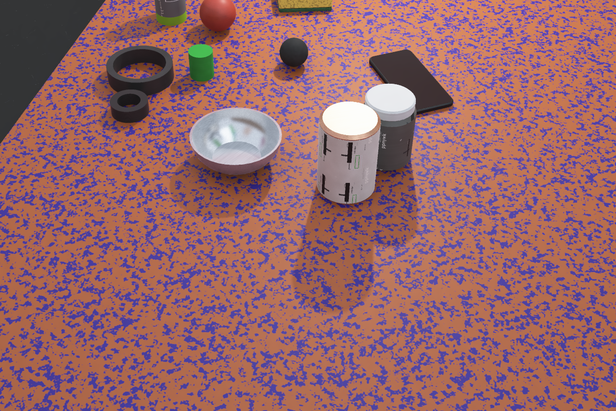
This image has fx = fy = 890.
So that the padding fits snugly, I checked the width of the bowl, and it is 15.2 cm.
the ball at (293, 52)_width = 5.4 cm
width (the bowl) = 15.2 cm
